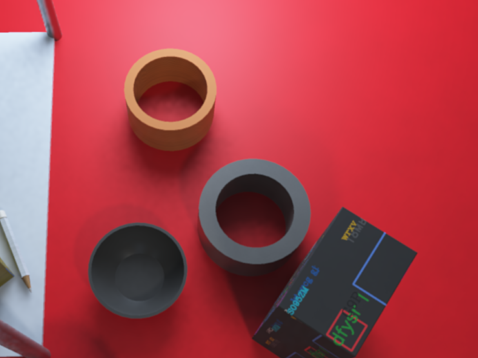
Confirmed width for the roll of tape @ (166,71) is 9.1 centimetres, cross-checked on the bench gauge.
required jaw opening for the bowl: 9.5 centimetres
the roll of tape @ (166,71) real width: 9.1 centimetres
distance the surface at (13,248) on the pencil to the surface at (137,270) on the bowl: 12.5 centimetres
